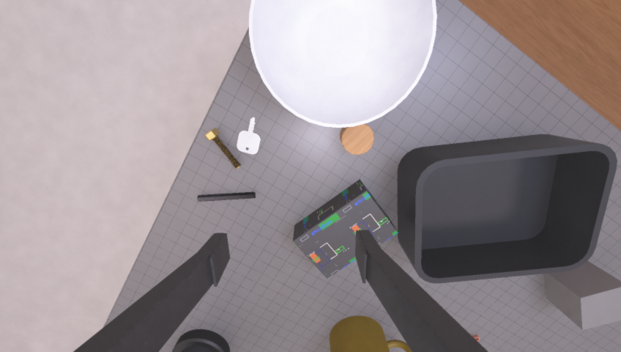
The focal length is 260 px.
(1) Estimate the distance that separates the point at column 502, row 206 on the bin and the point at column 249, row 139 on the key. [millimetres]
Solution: 353
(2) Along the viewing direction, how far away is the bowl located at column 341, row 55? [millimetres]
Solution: 299
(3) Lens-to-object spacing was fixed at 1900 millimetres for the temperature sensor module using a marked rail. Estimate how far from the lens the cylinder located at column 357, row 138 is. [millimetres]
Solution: 307
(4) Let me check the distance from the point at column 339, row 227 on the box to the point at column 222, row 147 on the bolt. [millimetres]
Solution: 176
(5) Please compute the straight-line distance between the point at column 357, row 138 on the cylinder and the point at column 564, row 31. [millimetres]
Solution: 602
